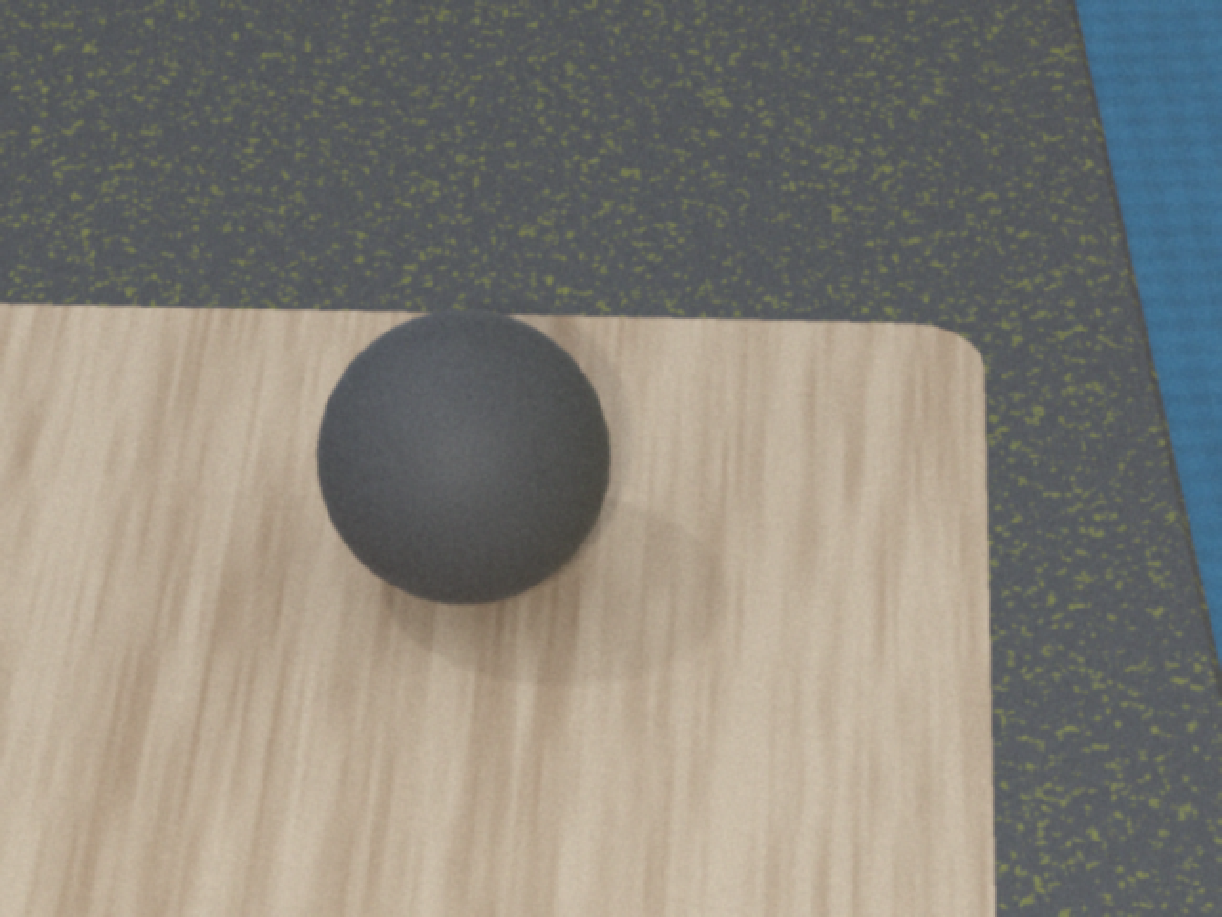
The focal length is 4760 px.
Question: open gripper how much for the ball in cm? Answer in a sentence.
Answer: The physical width of the ball comes out to 5.6 cm.

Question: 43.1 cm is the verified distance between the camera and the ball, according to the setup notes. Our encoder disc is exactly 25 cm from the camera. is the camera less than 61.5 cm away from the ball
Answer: Yes.

